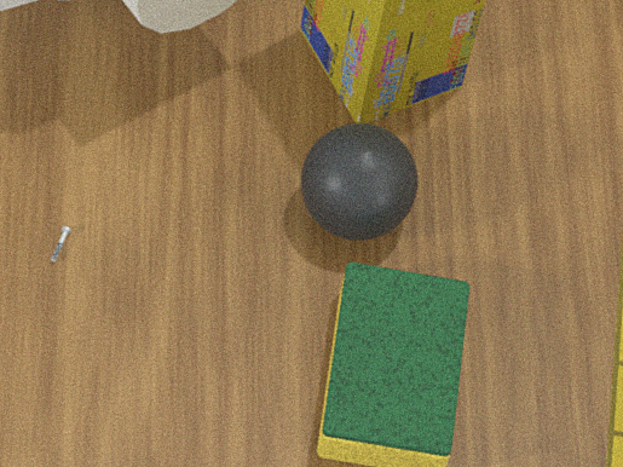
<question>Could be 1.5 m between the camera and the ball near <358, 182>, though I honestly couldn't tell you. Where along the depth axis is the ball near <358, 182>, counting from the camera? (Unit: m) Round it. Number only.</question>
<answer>1.3</answer>
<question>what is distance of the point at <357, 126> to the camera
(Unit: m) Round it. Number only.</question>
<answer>1.3</answer>
